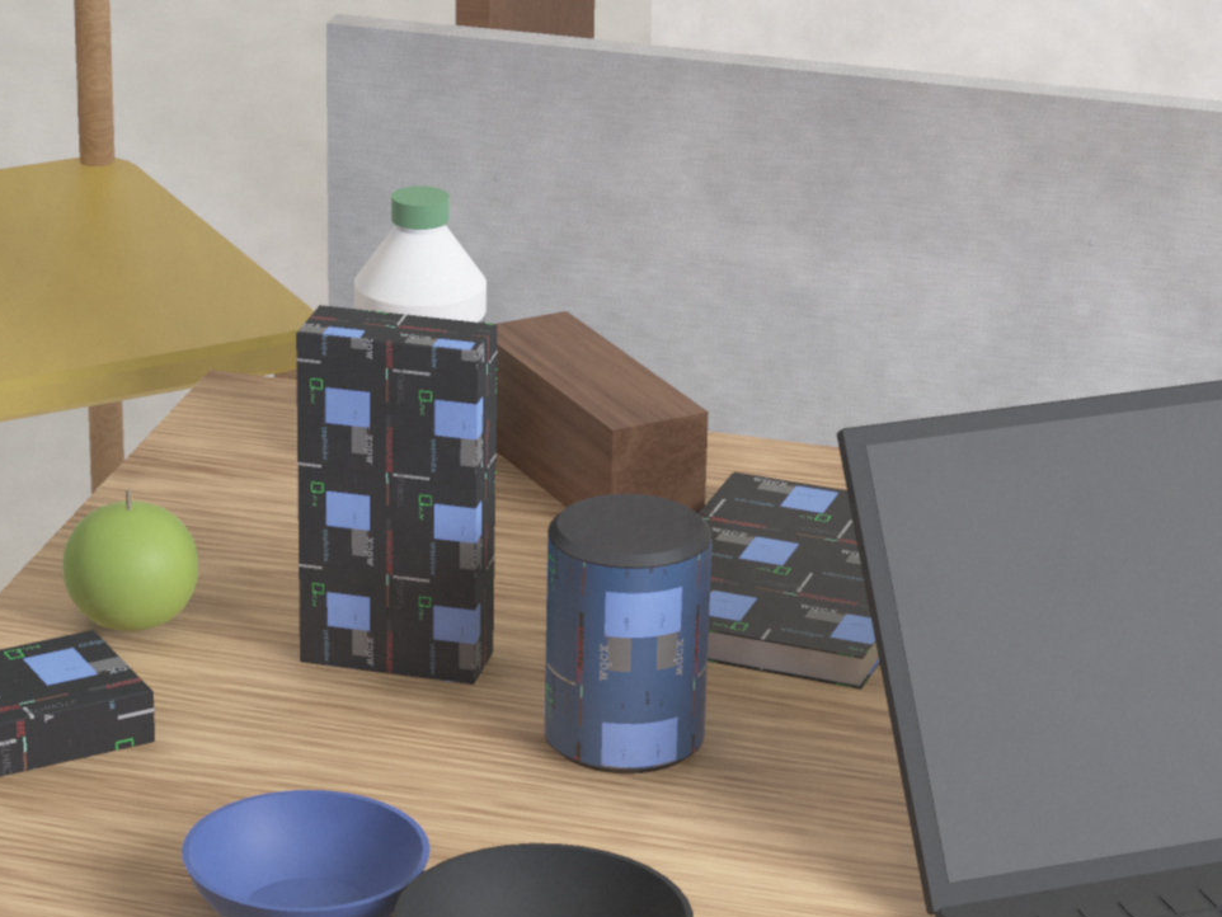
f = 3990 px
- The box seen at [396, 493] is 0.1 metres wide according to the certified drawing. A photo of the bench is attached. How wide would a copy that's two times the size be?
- 0.2 metres
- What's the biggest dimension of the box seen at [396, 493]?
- about 0.19 metres
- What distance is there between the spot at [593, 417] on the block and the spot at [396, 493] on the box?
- about 0.22 metres
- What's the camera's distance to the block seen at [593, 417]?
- about 2.21 metres
